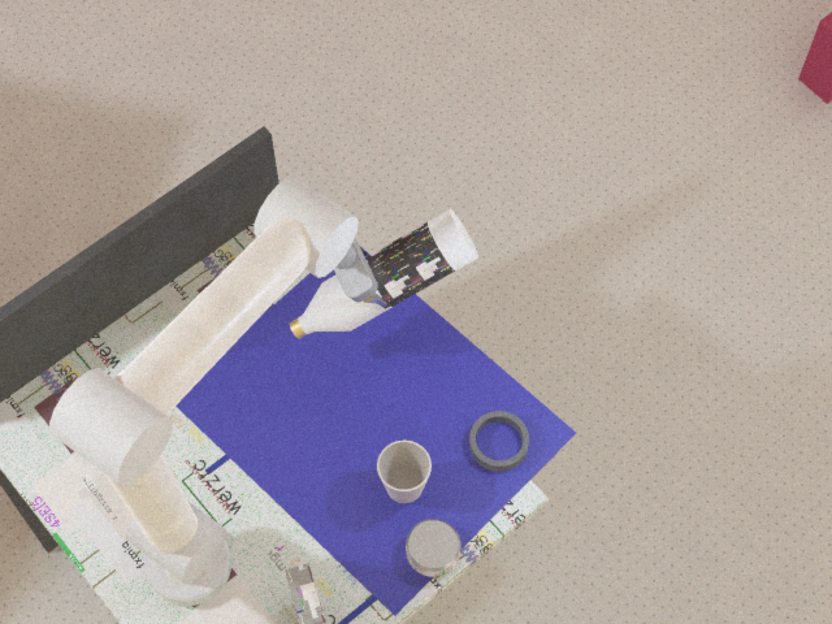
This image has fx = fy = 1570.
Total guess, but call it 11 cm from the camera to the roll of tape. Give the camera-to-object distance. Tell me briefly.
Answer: I'd estimate 254 cm.
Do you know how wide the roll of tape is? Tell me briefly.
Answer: 9 cm, roughly.
